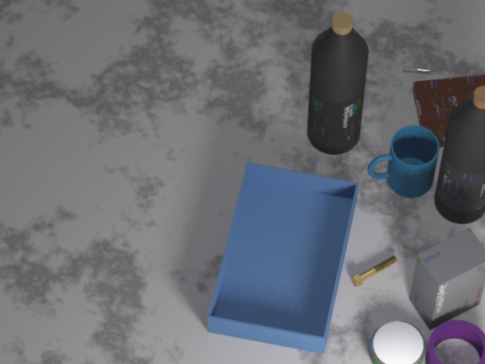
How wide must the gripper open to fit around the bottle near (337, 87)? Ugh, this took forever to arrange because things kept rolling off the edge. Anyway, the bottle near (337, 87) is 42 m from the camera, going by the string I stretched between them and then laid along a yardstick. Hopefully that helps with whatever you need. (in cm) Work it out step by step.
42 m can't be right, so I'll go by the picture.
Depth ≈ 261.7 cm
Edge pixels: (309, 81), (365, 86)
Size in the image = √((365 - 309)² + (86 - 81)²) = 56 px
Focal length ≈ 1680 px
Actual size = depth × size in the image / focal length = 261.7 × 56 / 1680 = 8.7 cm
